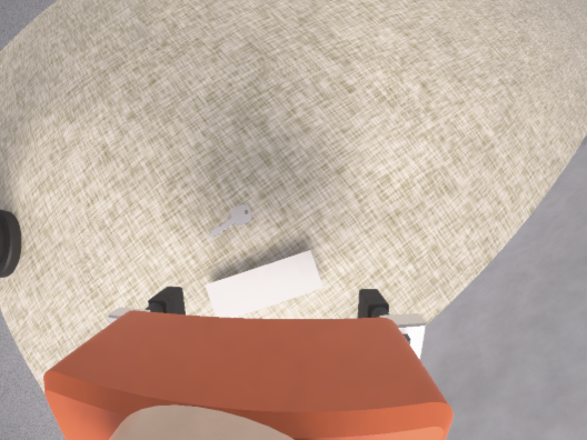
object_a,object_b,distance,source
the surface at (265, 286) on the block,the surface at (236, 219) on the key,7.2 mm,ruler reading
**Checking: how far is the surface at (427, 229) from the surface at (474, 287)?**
That's roughly 72.8 centimeters.

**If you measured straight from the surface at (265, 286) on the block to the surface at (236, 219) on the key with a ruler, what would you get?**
It looks closer to 7.2 centimeters, so I'd double-check that 7.2 mm.

